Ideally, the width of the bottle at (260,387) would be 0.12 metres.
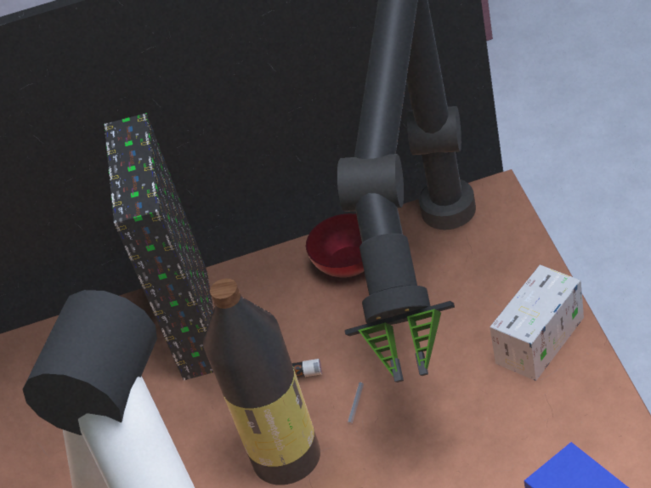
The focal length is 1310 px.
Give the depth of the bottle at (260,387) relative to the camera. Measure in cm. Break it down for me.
Real size ≈ 8.5 cm
Edges: (223, 394), (292, 366)
Size in the image = sqrt((292 - 223)^2 + (394 - 366)^2) = 74 px
Depth = focal length * real size / size in the image = 1310 * 8.5 / 74 = 150.5 cm
